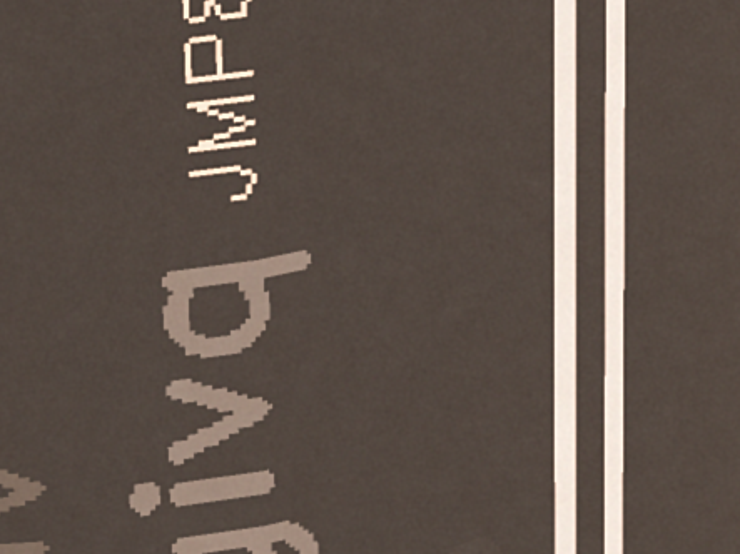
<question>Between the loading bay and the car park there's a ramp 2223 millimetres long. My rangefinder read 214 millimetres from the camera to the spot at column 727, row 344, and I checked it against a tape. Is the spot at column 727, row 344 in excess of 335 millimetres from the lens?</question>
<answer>No.</answer>
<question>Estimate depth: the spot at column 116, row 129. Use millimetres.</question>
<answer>192</answer>
